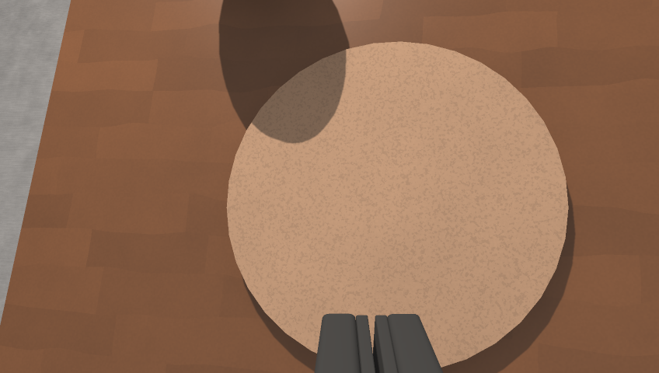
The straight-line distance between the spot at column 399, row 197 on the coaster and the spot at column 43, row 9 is 1616 mm.
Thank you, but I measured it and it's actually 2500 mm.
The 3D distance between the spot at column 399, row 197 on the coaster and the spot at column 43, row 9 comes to 2500 mm.
